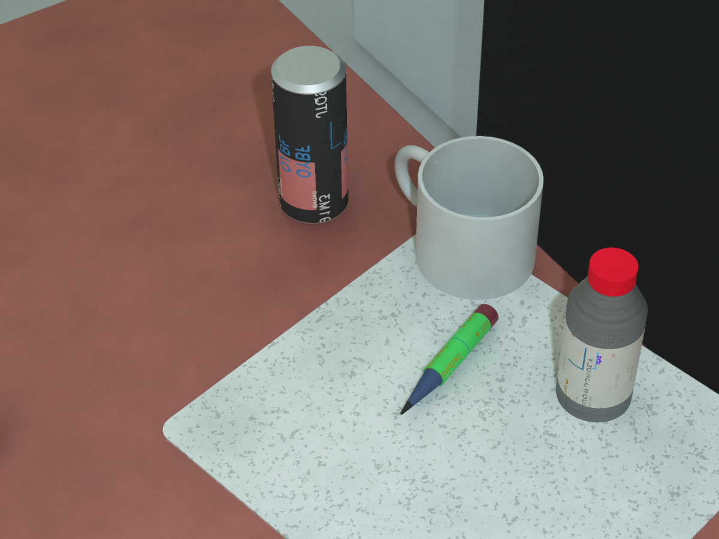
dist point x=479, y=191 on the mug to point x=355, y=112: 161 millimetres
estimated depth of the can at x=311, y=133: 1094 millimetres
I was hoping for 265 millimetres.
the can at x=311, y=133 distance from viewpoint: 1094 millimetres
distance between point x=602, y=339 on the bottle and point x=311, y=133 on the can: 267 millimetres
